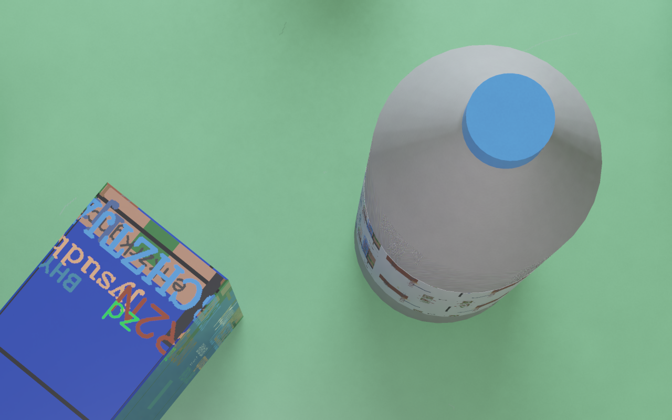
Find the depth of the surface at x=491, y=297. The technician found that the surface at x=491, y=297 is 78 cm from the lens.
78 cm
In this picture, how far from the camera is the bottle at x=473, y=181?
62.2 cm
